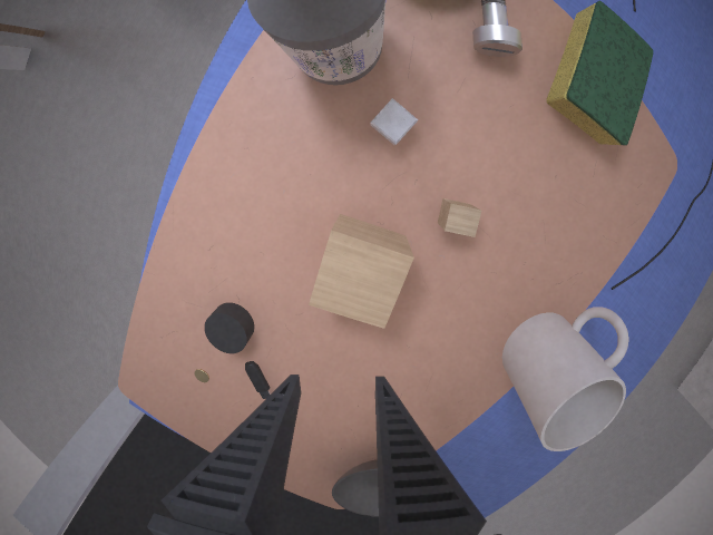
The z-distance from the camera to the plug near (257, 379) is 309 millimeters.
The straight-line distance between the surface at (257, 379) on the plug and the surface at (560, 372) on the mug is 284 millimeters.
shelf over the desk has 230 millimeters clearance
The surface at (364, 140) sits 234 millimeters from the camera.
